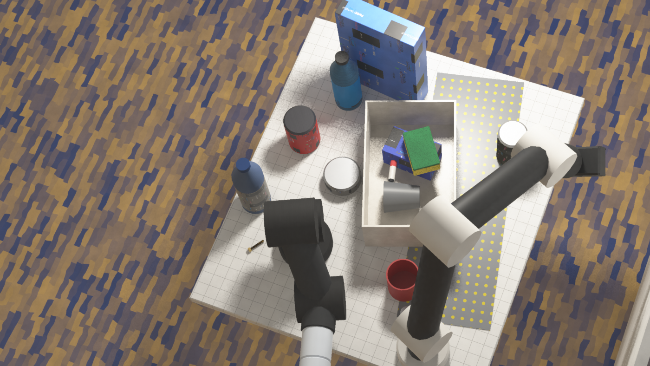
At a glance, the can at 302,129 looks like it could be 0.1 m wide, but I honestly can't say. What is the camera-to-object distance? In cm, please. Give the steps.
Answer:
Physical size ≈ 7.2 cm
Endpoints: (286, 133), (317, 125)
Size in the image = √((317 - 286)² + (133 - 125)²) = 32 px
Focal length ≈ 1310 px
Depth = focal length × physical size / size in the image = 1310 × 7.2 / 32 = 294.8 cm
